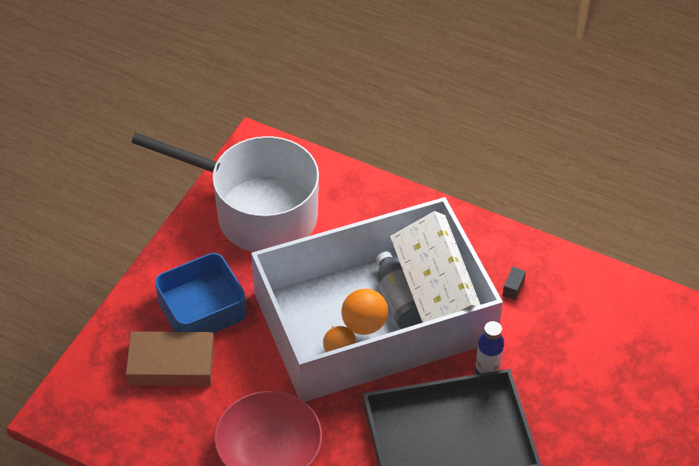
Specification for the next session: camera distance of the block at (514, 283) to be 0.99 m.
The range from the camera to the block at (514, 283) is 2.85 m.
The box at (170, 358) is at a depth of 2.73 m.
